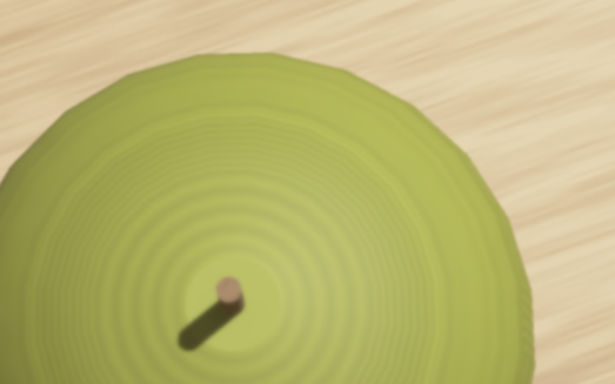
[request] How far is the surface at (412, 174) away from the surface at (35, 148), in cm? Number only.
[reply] 4.3
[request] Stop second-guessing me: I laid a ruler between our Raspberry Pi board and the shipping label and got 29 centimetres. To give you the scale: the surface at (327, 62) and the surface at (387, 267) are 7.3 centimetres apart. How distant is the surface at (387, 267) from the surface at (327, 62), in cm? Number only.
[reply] 7.3
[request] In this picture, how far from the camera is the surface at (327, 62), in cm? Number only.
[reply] 28.6
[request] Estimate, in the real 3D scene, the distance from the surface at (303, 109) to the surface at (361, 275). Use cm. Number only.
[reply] 2.1
